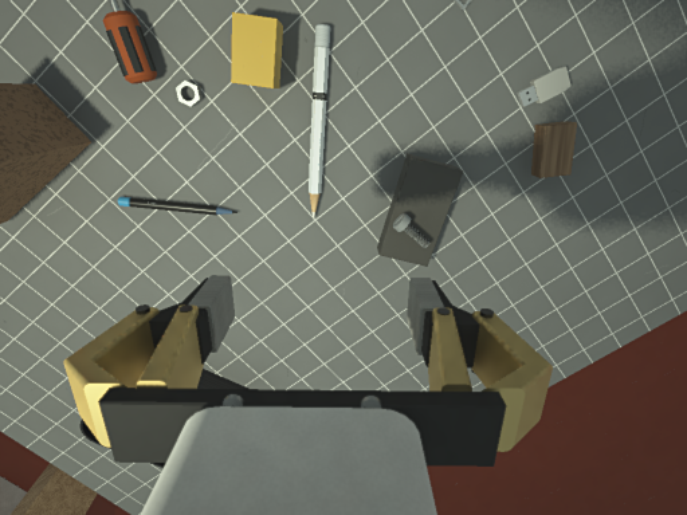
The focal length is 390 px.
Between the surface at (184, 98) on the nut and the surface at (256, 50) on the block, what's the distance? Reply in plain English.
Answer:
It's about 0.076 meters.
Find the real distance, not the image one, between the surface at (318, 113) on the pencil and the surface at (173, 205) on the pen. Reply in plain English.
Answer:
Around 0.145 meters.
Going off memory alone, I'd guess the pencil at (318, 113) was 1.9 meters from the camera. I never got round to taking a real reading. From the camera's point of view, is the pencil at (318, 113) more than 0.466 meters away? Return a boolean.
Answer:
False
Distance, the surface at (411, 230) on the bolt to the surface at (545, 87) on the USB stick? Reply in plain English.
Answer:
About 0.148 meters apart.
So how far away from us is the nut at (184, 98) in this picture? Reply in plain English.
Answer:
Around 0.303 meters.
